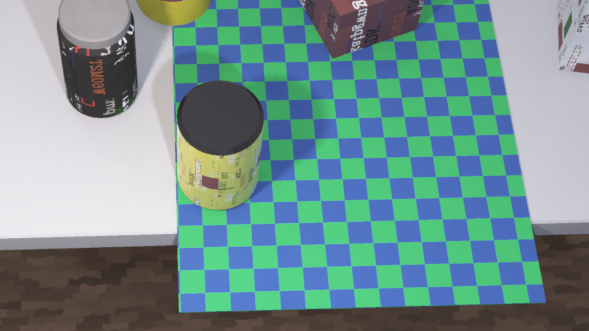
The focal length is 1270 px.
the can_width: 7 centimetres
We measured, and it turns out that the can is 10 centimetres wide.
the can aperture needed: 10 centimetres
